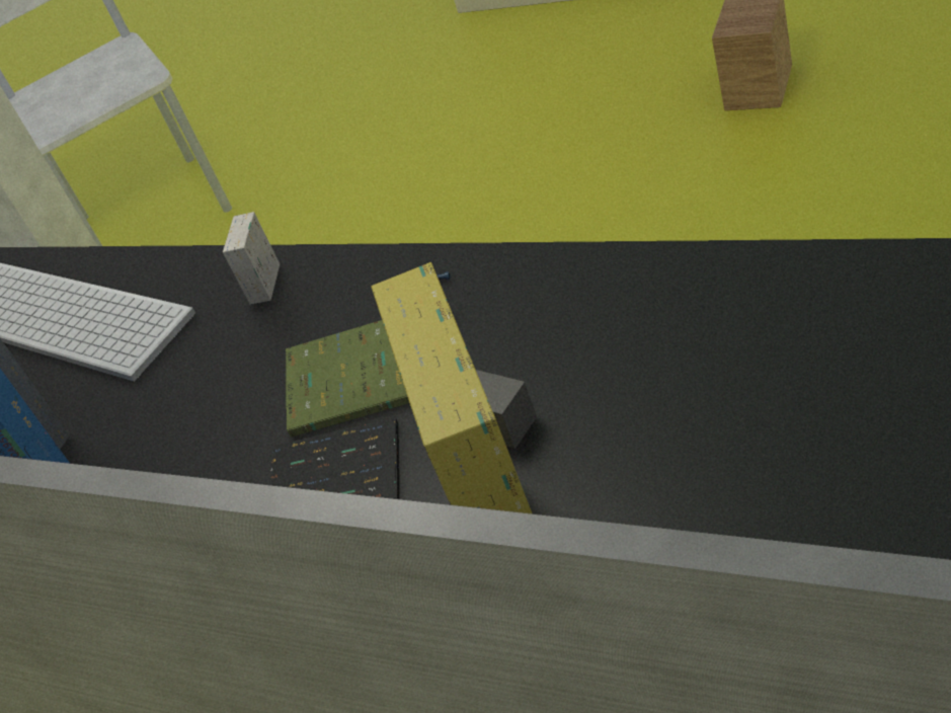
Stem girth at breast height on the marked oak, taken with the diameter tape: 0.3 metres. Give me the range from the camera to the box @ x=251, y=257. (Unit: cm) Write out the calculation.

Real size ≈ 11.0 cm
Opposite edges: (233, 221), (271, 297)
Size in the image = √((271 - 233)² + (297 - 221)²) = 85 px
Focal length ≈ 1210 px
Distance from the camera = focal length · real size / size in the image = 1210 · 11.0 / 85 = 156.6 cm
